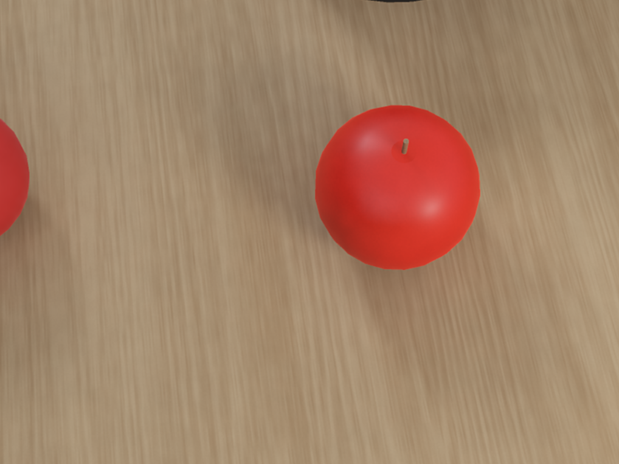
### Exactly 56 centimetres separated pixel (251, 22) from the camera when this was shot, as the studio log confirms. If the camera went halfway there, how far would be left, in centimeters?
28

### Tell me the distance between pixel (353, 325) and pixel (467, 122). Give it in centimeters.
13.5

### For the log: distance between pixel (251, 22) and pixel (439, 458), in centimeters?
26.9

